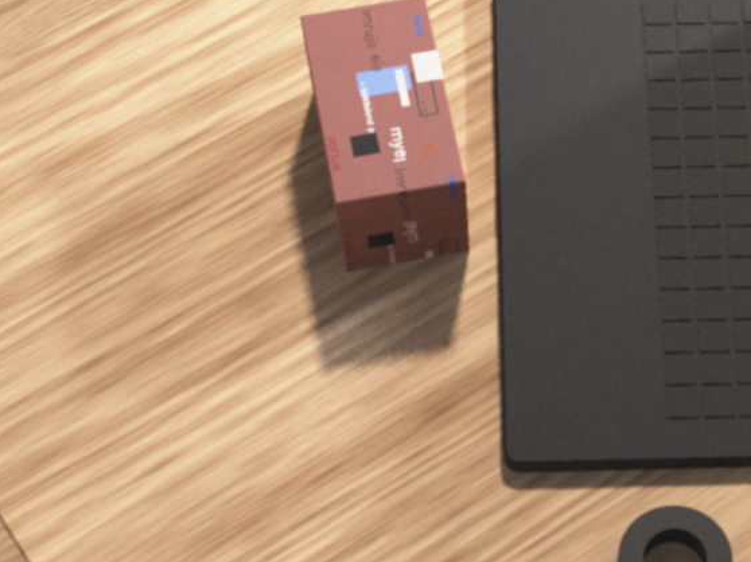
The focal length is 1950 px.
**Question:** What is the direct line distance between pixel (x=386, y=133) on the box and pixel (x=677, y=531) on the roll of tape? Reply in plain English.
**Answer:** About 255mm.

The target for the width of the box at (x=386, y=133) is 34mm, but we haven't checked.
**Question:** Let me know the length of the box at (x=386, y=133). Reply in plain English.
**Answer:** It comes to about 136mm.

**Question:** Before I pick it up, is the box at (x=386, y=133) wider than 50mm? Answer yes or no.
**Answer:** yes

